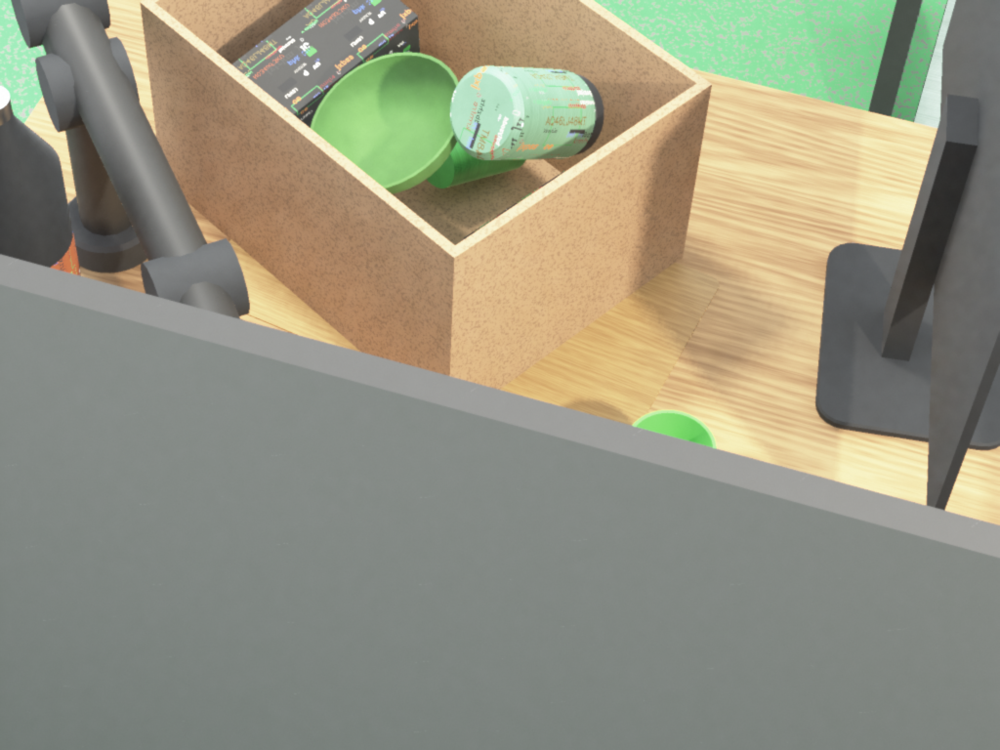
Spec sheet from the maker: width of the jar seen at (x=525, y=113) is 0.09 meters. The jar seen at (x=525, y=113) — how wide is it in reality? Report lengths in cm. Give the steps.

True span ≈ 9.0 cm (as stated)
So the width is 9.0 cm.
